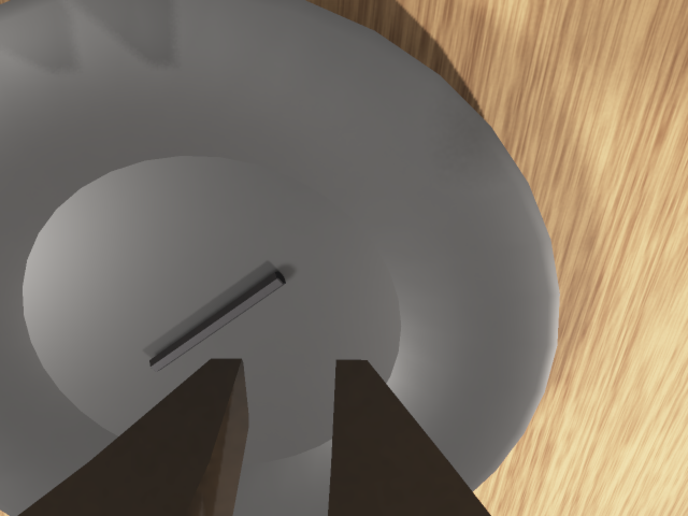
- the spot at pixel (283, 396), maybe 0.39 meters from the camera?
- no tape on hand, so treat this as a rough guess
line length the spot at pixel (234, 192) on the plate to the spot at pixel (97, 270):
0.046 meters
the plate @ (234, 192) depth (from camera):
0.15 meters
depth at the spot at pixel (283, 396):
0.183 meters
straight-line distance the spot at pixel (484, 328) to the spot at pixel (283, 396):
0.066 meters
